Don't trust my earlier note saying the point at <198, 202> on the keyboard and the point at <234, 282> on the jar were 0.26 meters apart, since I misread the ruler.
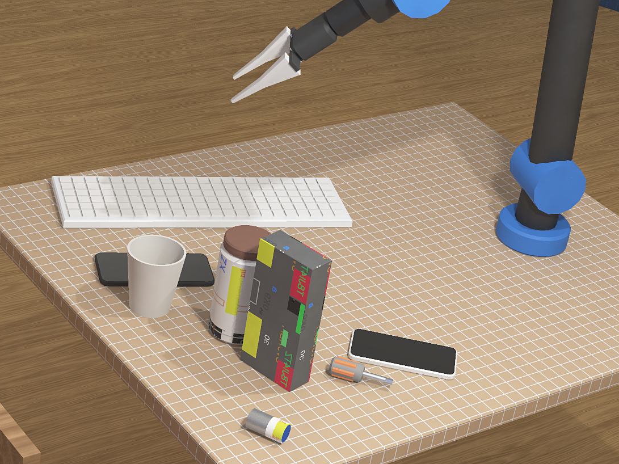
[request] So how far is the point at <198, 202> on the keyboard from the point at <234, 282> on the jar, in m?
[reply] Close to 0.35 meters.
